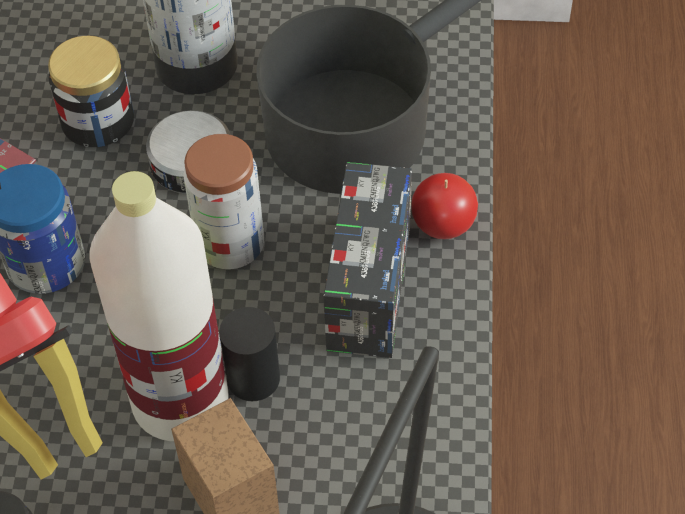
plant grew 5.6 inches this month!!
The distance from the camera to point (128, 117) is 57.4 inches.
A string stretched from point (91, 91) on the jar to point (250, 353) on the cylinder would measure 13.4 inches.
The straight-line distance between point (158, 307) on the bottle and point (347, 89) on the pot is 18.9 inches.
